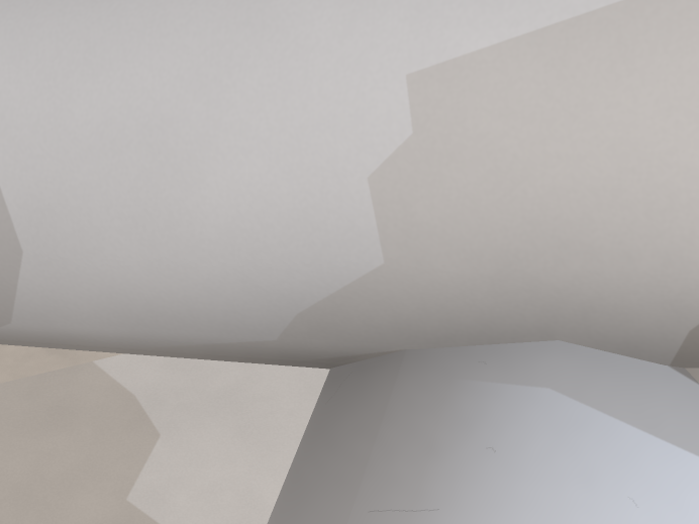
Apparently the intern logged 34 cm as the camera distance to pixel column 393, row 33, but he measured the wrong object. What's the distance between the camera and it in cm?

Pixel column 393, row 33 sits about 16.7 cm away.

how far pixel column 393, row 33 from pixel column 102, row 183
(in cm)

5 cm

